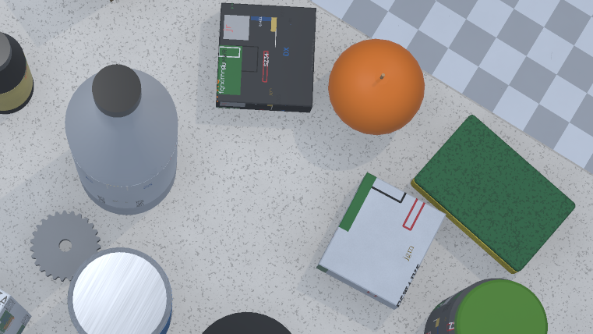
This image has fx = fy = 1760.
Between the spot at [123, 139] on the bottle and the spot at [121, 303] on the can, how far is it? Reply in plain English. About 153 mm.
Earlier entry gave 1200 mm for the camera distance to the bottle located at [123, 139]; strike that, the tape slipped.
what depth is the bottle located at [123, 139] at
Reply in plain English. 1138 mm.
